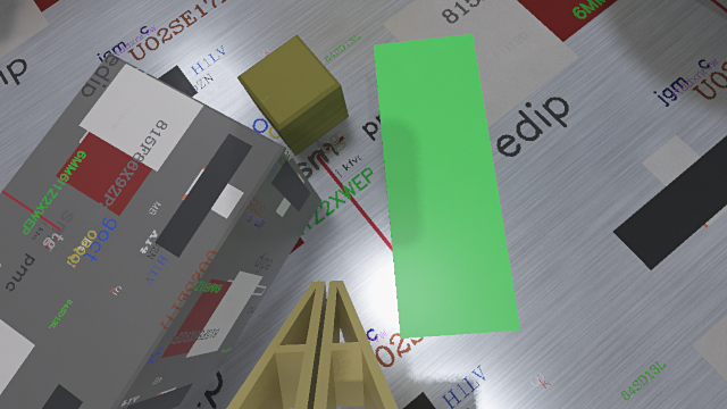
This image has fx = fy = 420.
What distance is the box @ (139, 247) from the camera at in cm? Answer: That's 10.1 centimeters.
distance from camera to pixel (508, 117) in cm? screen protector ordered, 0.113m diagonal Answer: Estimated at 16 centimeters.
